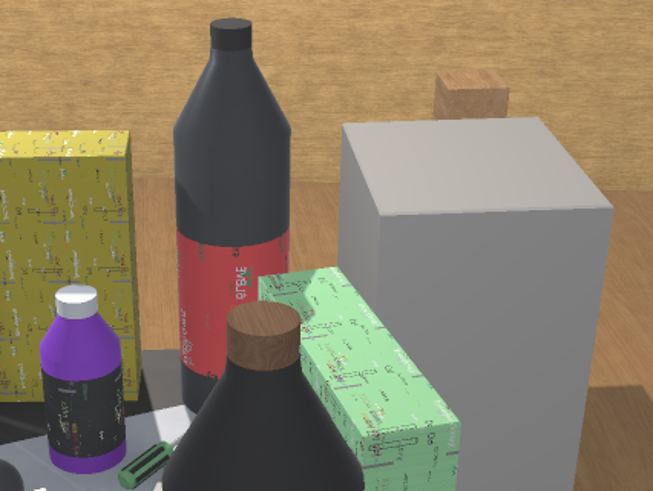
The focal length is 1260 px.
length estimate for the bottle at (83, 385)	0.145 m
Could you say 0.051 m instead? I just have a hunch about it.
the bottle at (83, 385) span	0.145 m
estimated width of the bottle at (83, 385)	0.057 m
